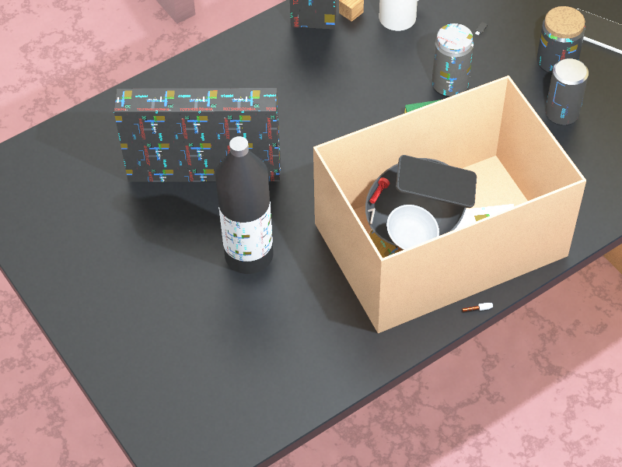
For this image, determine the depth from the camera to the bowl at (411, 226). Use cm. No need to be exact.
229 centimetres
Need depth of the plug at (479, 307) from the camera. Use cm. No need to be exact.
235 centimetres
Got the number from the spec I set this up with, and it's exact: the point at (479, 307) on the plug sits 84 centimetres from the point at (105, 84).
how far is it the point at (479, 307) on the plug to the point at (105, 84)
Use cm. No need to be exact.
84 centimetres
